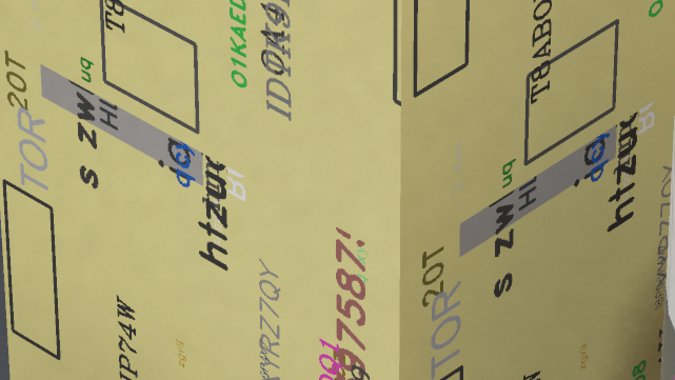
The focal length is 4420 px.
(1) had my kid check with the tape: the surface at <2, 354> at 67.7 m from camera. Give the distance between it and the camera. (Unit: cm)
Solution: It looks closer to 67.7 centimeters, so I'd double-check that 67.7 m.
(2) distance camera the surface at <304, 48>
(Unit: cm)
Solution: 50 centimeters, roughly.
